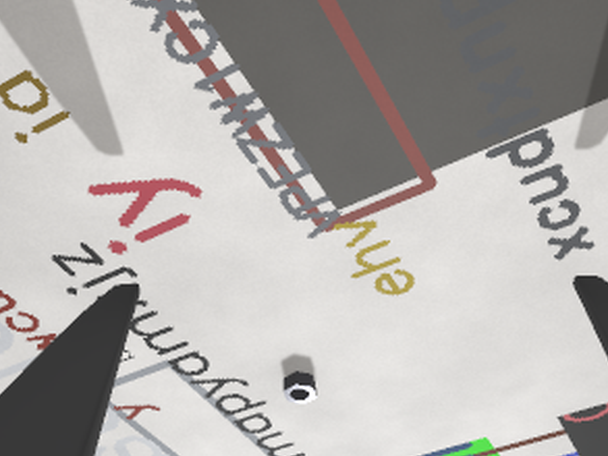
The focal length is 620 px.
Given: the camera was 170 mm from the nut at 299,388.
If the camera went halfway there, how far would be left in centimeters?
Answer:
8.5
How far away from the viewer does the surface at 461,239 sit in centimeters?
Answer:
13.5
